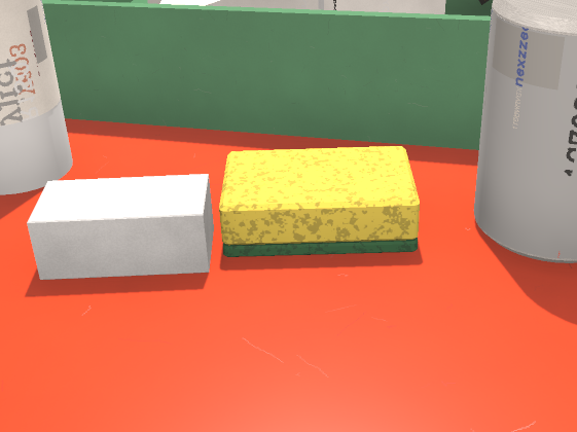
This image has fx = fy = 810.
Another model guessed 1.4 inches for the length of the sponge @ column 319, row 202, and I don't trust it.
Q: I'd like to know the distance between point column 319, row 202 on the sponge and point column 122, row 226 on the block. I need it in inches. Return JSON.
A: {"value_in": 3.4}
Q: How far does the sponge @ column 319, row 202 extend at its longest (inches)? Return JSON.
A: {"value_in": 3.5}
